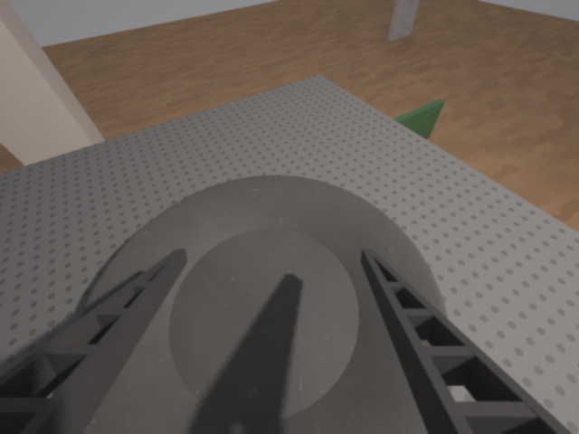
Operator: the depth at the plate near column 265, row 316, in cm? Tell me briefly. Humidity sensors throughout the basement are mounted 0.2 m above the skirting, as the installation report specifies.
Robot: The camera is 14.9 cm from the plate near column 265, row 316.
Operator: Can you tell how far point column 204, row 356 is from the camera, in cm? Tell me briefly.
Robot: Estimated at 13.7 cm.
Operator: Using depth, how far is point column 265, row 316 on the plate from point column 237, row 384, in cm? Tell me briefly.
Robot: About 3.5 cm.
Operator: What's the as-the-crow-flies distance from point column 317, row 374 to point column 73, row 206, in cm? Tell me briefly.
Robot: They're about 23.1 cm apart.
